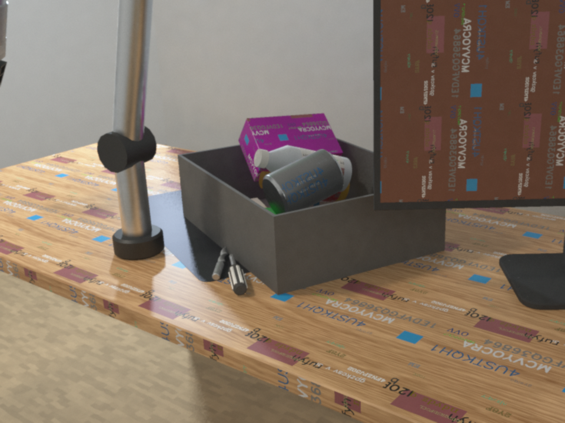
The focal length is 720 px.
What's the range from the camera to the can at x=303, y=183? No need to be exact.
1.09 metres.

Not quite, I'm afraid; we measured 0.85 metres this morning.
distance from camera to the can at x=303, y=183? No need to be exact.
0.85 metres.

